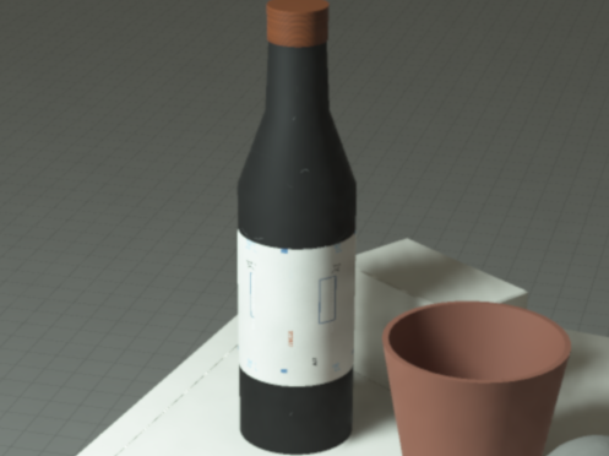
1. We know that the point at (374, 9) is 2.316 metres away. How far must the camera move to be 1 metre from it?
1.316 metres.
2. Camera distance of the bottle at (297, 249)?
0.742 metres.
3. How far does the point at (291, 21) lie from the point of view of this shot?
0.719 metres.
